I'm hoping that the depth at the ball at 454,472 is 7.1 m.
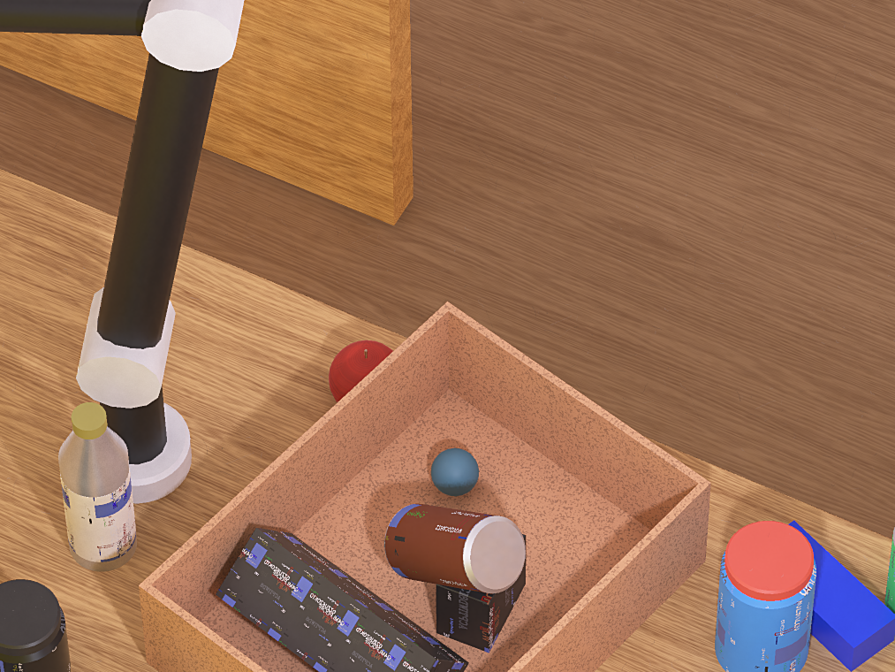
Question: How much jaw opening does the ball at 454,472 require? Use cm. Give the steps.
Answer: Distance from the camera: about 411.9 cm
Opposite edges: (431, 472), (478, 472)
Apparent span = 478 - 431 = 47 px
Focal length: about 4660 px
Real span = distance from the camera * apparent span / focal length = 411.9 * 47 / 4660 = 4.2 cm
